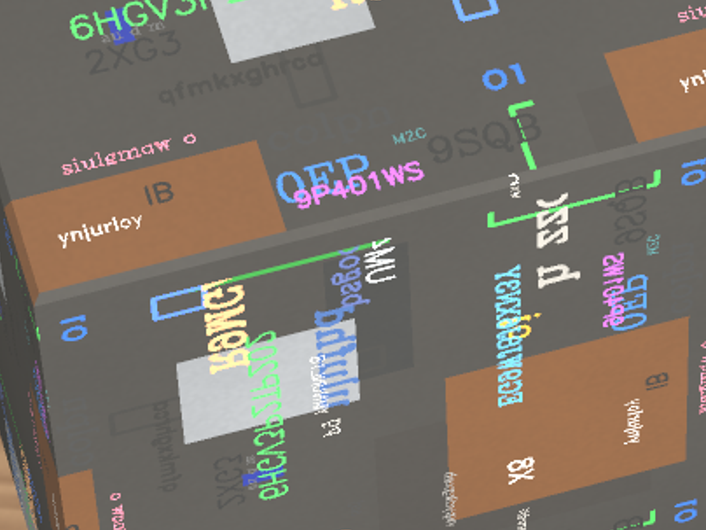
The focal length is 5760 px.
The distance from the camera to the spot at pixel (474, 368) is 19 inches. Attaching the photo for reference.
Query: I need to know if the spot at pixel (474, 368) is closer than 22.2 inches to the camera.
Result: yep
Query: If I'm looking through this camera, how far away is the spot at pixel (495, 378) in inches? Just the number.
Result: 19.1
